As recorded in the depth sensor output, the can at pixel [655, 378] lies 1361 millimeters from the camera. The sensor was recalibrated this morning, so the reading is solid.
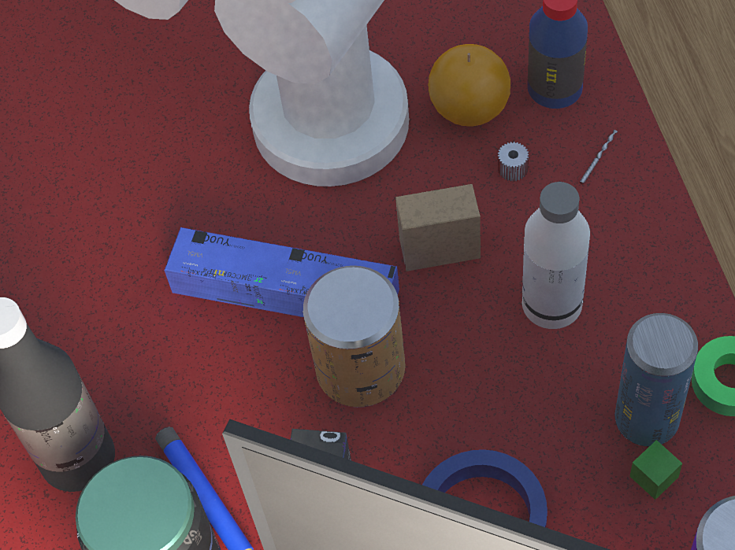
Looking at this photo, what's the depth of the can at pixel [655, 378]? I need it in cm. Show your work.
Distance from the camera = 136.1 cm (as stated)
So the depth is 136.1 cm.
